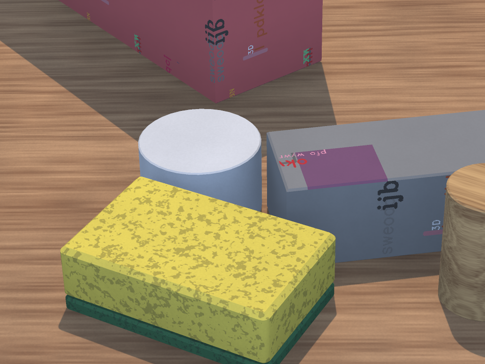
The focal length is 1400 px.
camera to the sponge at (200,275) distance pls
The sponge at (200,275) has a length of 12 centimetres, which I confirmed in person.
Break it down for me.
True size = 12.0 cm (from the question)
Edge pixels: (82, 229), (319, 313)
Apparent size = √((319 - 82)² + (313 - 229)²) = 251 px
Distance = focal length · true size / apparent size = 1400 · 12.0 / 251 = 66.9 cm
